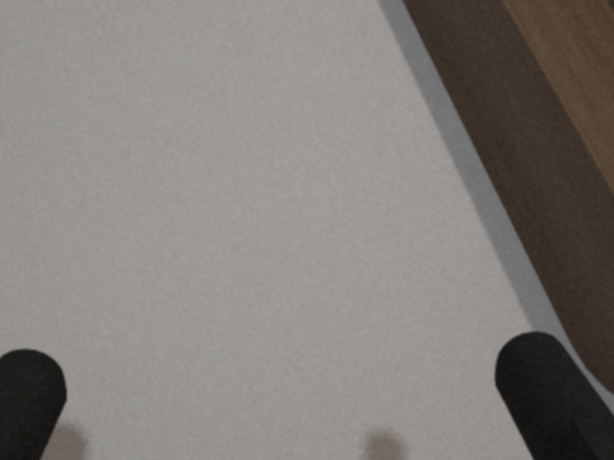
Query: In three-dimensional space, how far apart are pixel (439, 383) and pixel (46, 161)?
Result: approximately 5.4 in
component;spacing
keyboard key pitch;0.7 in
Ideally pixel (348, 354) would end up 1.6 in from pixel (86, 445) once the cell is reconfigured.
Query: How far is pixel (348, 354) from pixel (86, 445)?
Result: approximately 3.1 in
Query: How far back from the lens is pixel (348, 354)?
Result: approximately 8 in
